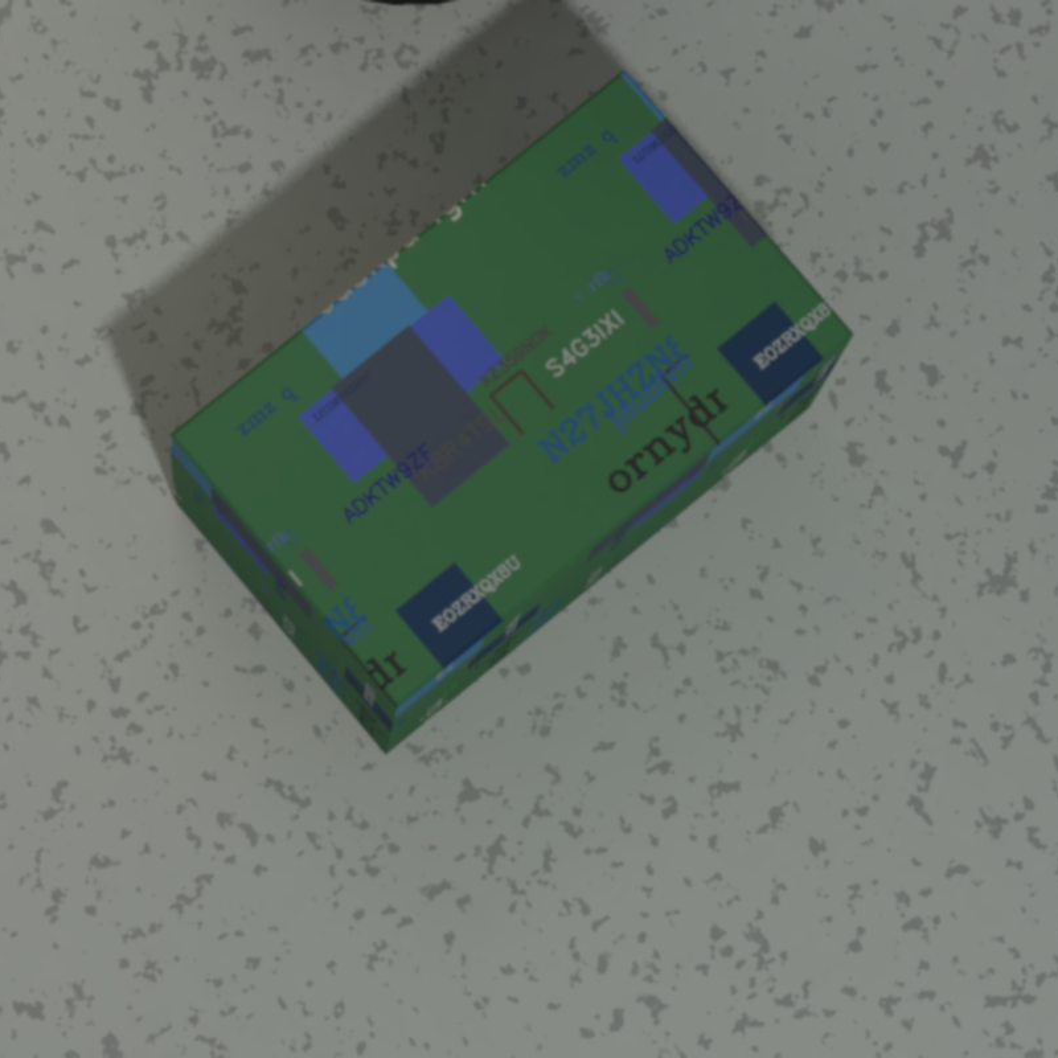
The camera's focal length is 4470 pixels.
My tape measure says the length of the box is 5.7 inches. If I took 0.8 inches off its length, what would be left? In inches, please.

That would be 4.9 inches.

